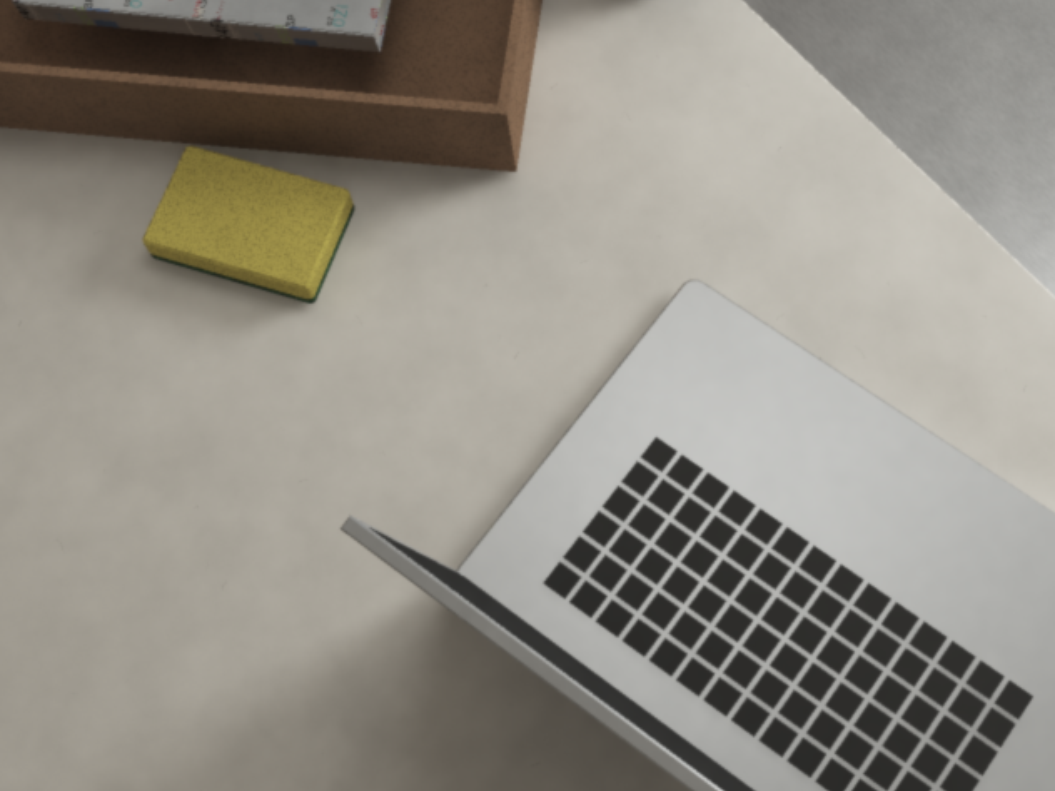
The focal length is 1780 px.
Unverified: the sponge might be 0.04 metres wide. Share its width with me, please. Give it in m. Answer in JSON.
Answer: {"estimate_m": 0.08}
